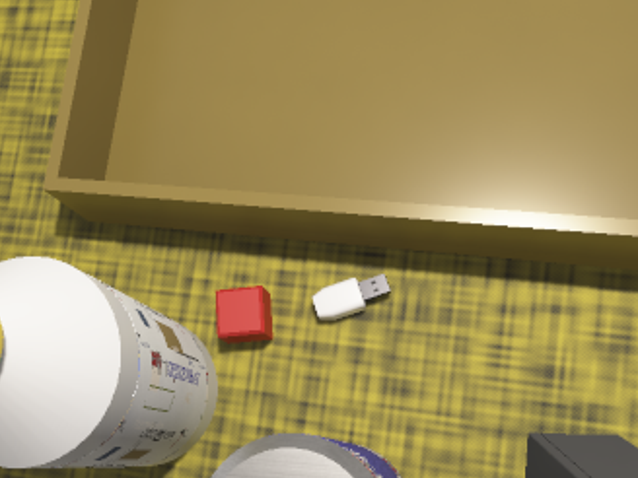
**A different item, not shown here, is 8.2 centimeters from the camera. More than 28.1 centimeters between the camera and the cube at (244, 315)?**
yep

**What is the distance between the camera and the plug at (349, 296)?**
33.7 centimeters

